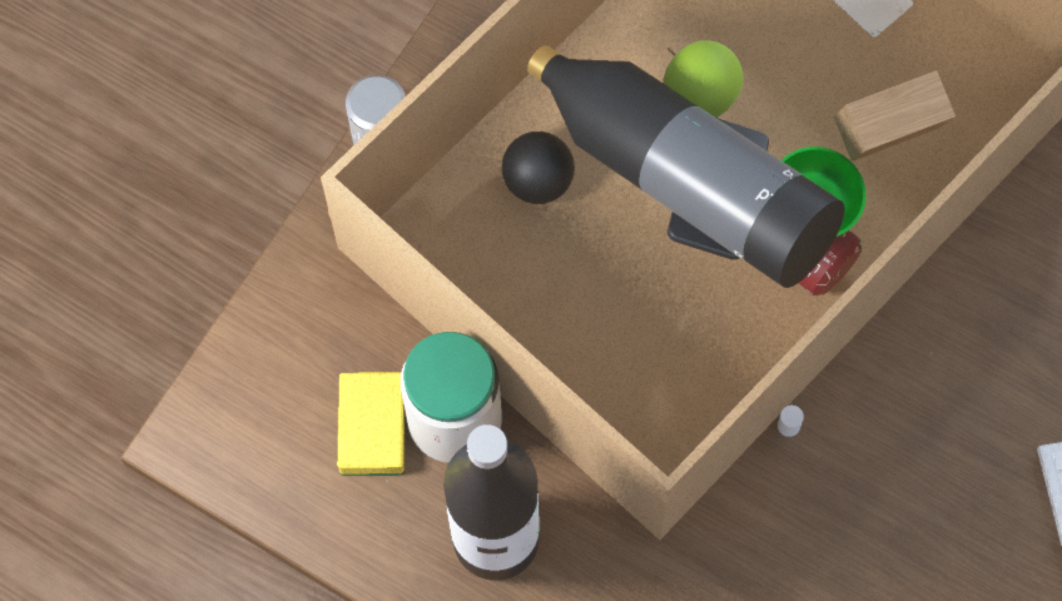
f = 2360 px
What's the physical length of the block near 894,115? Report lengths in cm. 10 centimetres
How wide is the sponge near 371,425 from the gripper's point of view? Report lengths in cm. 6 centimetres
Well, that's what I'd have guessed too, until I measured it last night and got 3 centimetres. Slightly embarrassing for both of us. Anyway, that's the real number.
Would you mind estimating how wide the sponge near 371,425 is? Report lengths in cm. 3 centimetres
